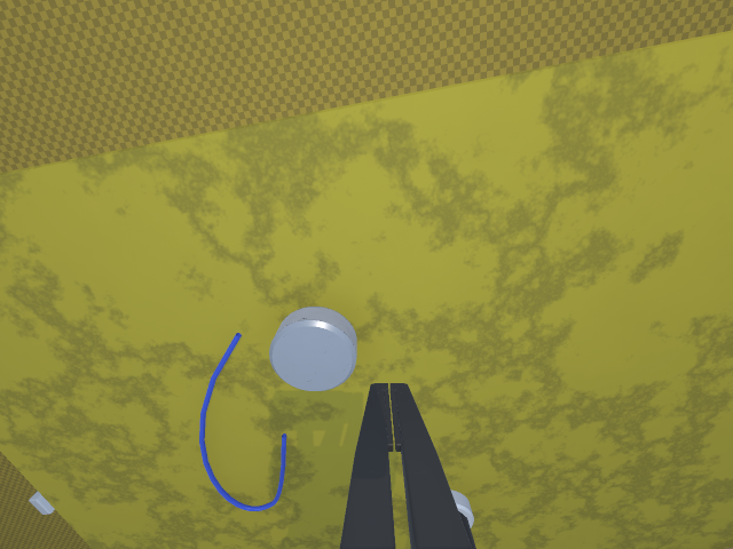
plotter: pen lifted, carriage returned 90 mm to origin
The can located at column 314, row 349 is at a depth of 264 mm.
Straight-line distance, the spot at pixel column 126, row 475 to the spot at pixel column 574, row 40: 1377 mm.
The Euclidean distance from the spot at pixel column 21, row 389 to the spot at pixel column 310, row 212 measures 406 mm.
